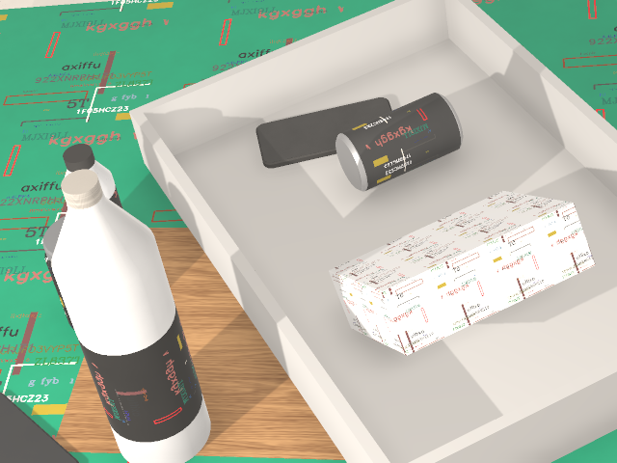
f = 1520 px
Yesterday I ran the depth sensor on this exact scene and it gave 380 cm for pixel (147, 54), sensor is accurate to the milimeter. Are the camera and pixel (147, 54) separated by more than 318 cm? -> yes
